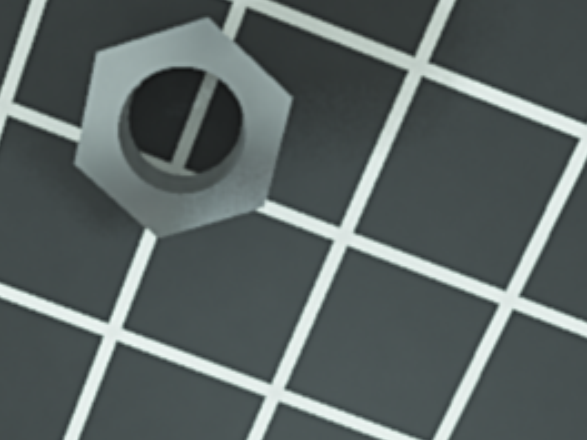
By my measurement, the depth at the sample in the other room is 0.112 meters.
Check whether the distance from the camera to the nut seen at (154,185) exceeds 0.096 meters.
yes
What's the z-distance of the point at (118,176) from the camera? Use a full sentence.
The point at (118,176) sits 0.131 meters from the camera.
